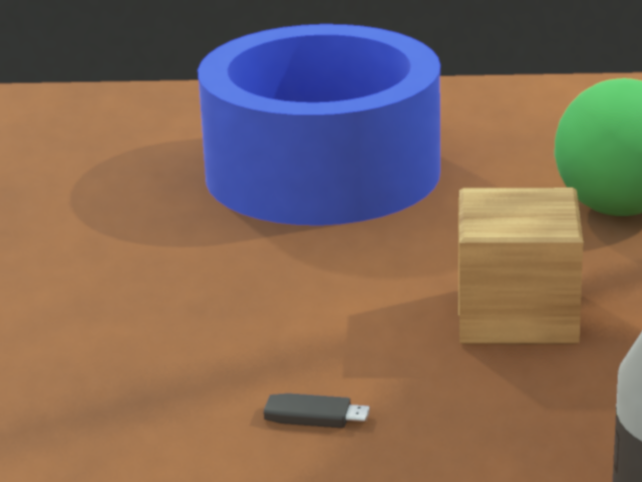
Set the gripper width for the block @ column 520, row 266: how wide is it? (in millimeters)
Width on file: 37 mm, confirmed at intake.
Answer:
Based on your figure, 37 mm.
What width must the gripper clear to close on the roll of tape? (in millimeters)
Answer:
84 mm wide.
